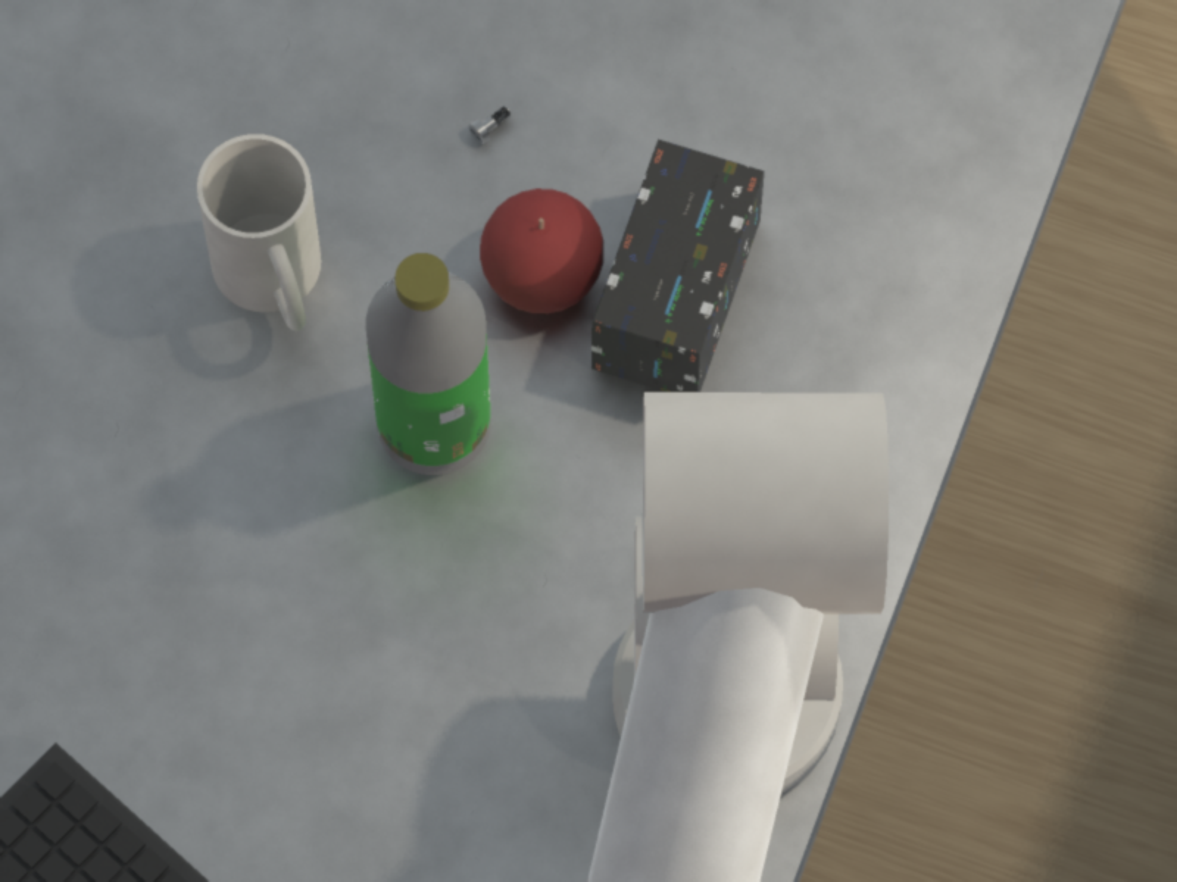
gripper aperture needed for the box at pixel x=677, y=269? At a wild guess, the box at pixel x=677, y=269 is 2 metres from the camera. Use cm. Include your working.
Depth: about 274.4 cm
Endpoints: (619, 249), (734, 289)
Size in the image = sqrt((734 - 619)^2 + (289 - 249)^2) = 122 px
Focal length: about 4650 px
Actual size = depth * size in the image / focal length = 274.4 * 122 / 4650 = 7.2 cm
